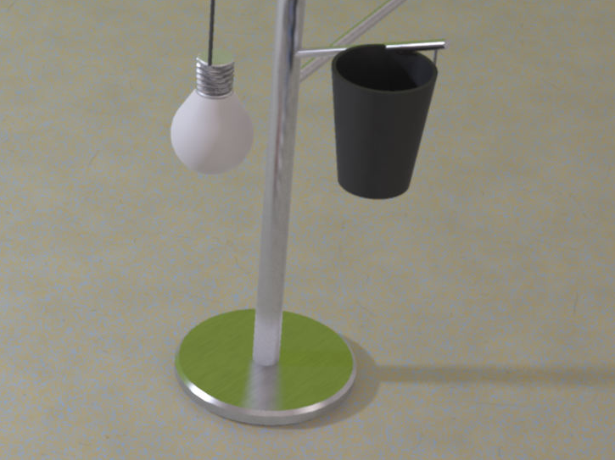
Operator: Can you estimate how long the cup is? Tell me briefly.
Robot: My estimate is 0.3 feet.
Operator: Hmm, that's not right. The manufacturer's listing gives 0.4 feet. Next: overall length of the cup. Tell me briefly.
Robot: You said it's 0.4 feet.
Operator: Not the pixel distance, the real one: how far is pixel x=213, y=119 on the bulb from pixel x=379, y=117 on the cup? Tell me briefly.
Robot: I get 0.5 feet.
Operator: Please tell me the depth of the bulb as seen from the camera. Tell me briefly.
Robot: Depth: 5.6 feet.
